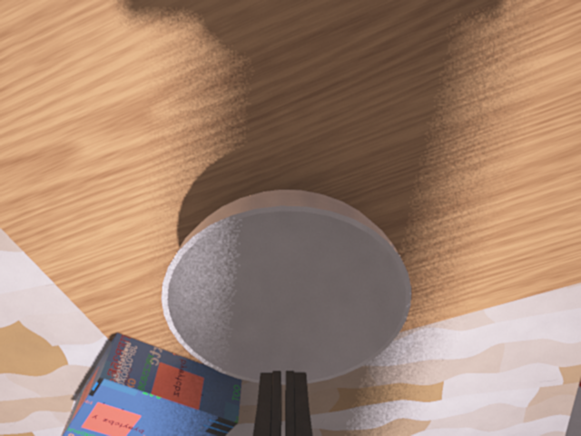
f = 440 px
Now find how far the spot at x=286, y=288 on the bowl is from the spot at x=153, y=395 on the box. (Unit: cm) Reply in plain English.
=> 12.5 centimetres or so.
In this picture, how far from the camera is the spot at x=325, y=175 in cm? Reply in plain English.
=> Roughly 26.5 centimetres from the viewpoint.
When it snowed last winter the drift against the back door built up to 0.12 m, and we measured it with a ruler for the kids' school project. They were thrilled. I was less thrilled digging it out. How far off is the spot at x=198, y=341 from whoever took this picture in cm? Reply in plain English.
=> 27.3 centimetres or so.
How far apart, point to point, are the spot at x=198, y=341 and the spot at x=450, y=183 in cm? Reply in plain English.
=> 18.5 centimetres or so.
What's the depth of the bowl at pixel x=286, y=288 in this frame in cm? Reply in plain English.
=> Roughly 31 centimetres.
